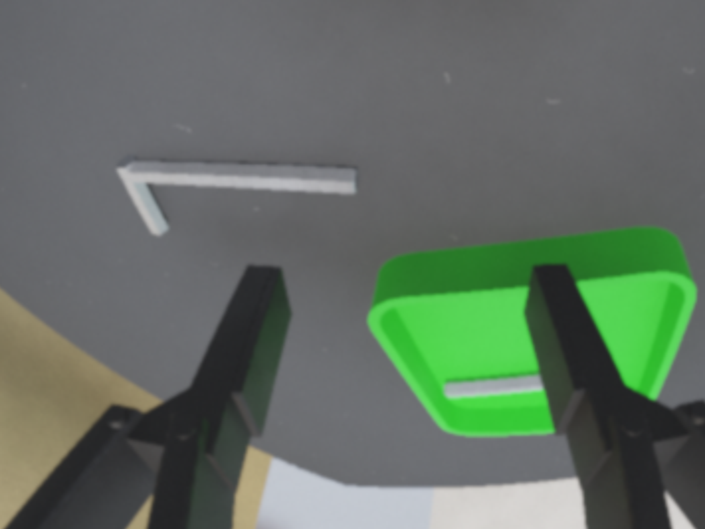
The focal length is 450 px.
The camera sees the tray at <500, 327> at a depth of 0.161 metres.
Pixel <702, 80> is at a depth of 0.073 metres.
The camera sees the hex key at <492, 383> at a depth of 0.189 metres.
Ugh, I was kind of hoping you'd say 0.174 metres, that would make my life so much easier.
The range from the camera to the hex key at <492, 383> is 0.189 metres.
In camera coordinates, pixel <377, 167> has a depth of 0.117 metres.
